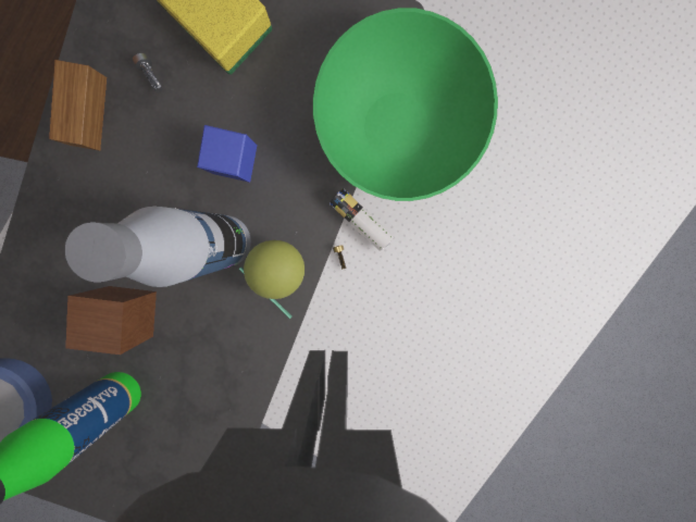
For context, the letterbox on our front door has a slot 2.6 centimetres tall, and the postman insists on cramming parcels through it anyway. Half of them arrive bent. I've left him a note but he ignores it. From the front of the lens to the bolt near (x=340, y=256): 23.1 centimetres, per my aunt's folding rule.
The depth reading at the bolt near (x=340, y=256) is 23.1 centimetres.
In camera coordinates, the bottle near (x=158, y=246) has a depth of 13 centimetres.
